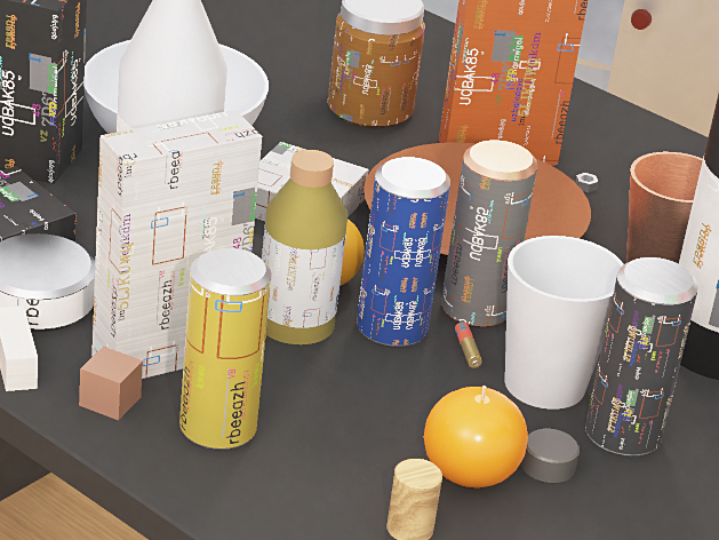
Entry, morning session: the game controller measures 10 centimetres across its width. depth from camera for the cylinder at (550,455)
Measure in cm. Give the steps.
Physical size: about 3.4 cm
Endpoints: (526, 449), (576, 463)
Size in pixels = sqrt((576 - 526)^2 + (463 - 449)^2) = 52 px
Focal length: about 2110 px
Depth = focal length * physical size / size in pixels = 2110 * 3.4 / 52 = 138.0 cm
